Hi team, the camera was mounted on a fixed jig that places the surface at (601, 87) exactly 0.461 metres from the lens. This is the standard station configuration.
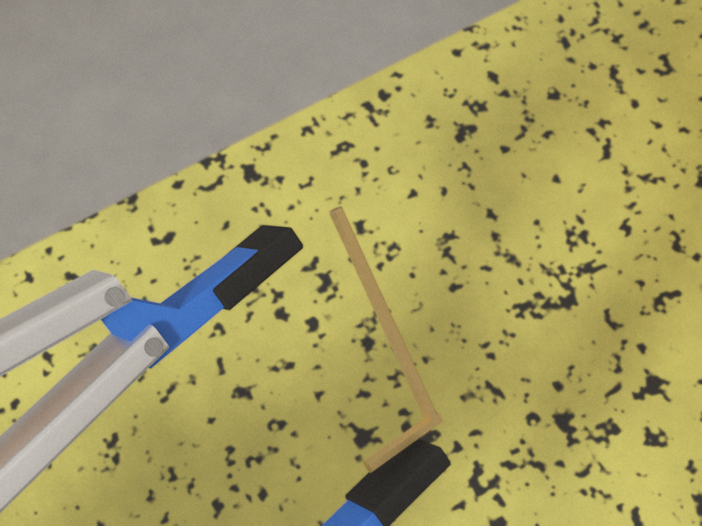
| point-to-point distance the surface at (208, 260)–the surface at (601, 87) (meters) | 0.171 |
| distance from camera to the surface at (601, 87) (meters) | 0.461 |
